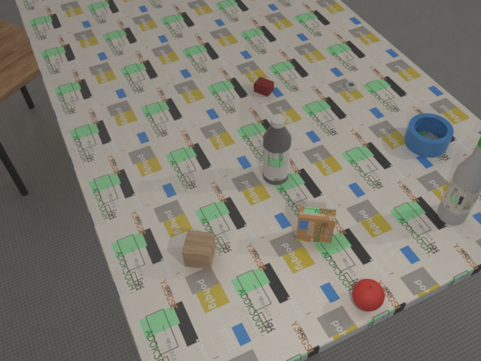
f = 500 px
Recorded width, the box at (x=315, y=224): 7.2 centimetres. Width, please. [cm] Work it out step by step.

Real size ≈ 7.2 cm (from the question)
There's nothing to calculate: the width is 7.2 cm.
